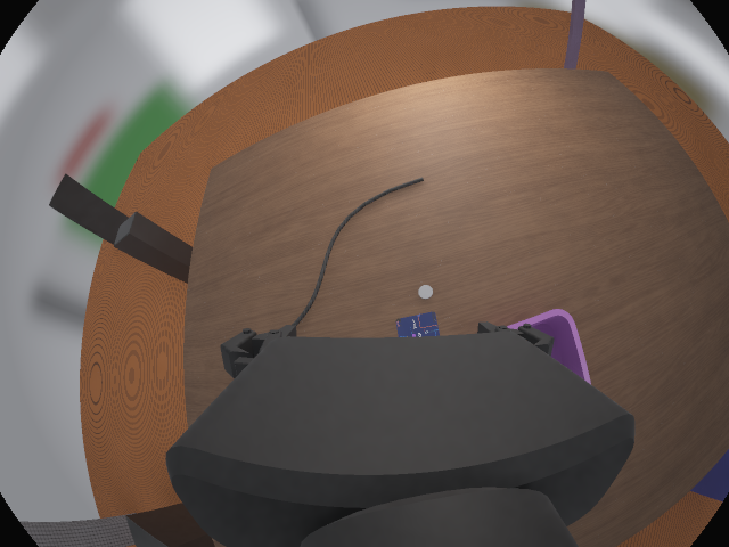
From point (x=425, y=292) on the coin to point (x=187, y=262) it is 53 inches.
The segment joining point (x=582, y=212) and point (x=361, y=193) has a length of 15 inches.
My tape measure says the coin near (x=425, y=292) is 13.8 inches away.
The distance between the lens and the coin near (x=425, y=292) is 13.8 inches.
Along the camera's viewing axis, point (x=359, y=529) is 0.8 inches out.
